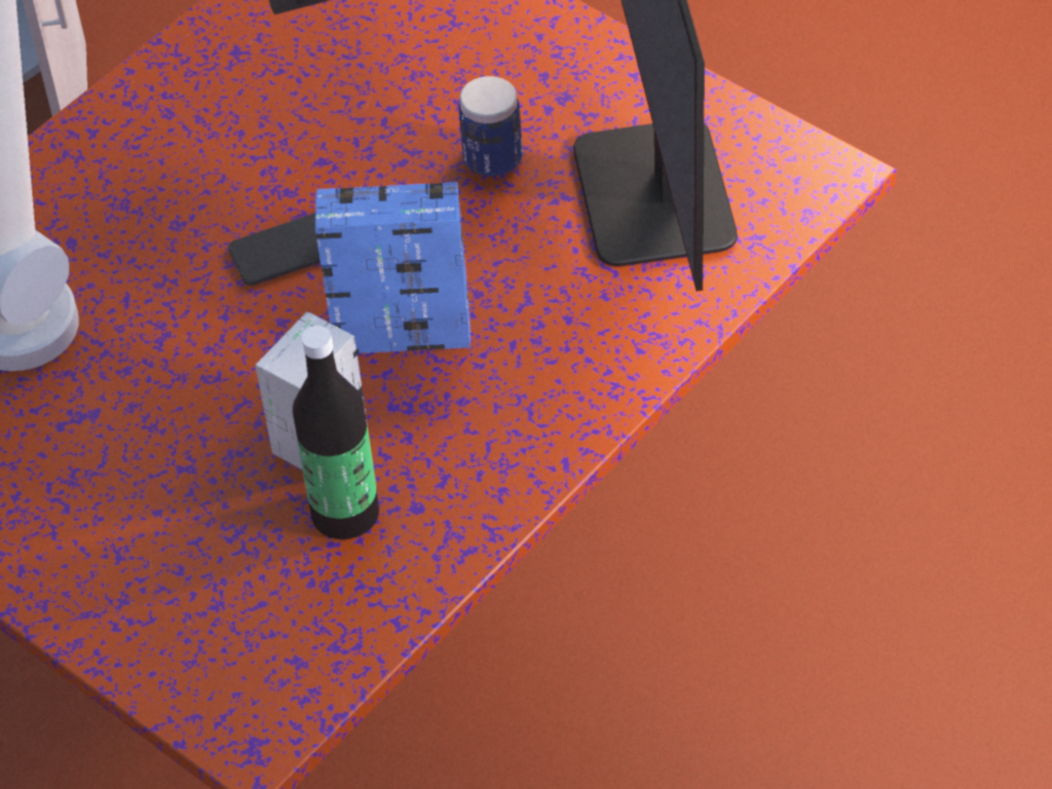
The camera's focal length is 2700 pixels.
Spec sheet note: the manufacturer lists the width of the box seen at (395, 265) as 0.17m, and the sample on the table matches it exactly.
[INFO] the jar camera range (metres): 3.46
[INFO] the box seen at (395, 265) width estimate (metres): 0.17
